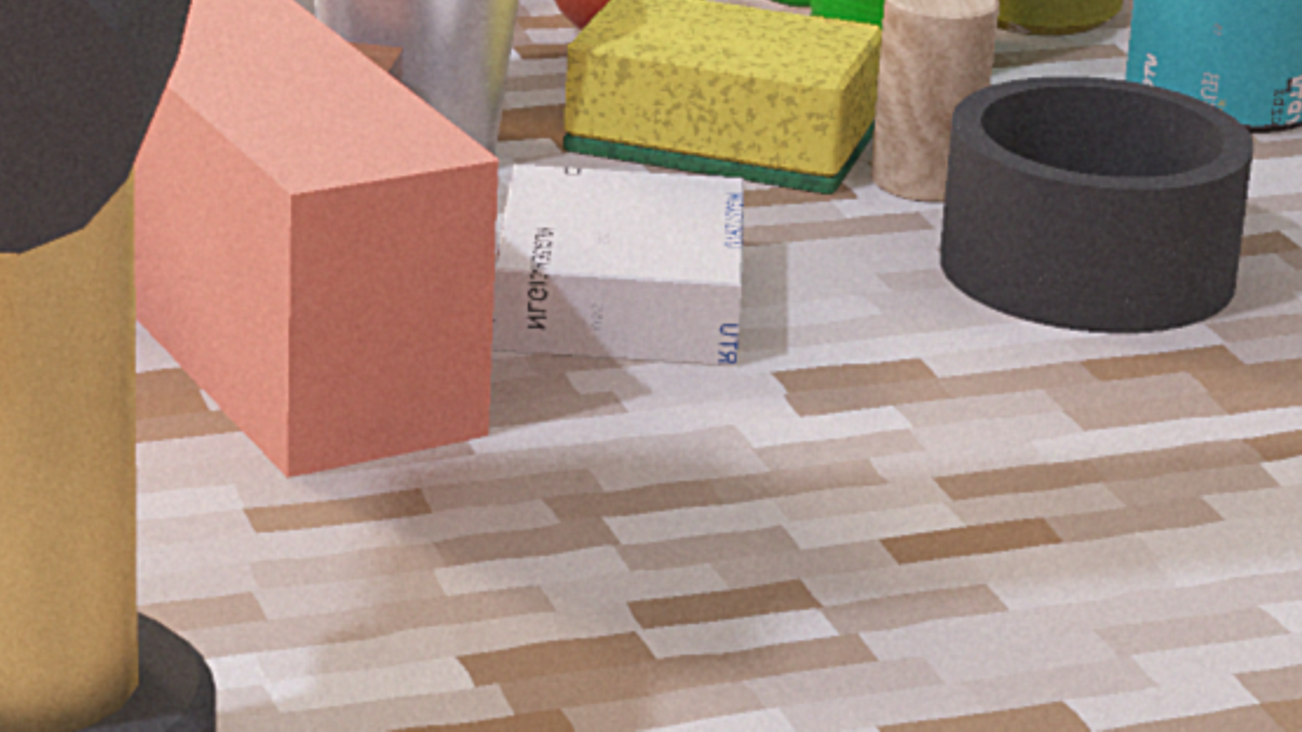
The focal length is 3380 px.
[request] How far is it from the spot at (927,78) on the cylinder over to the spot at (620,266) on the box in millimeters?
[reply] 158 mm.
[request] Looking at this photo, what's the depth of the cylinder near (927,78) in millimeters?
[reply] 1100 mm.
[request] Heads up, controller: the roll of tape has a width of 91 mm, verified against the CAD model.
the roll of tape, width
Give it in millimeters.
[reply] 91 mm.
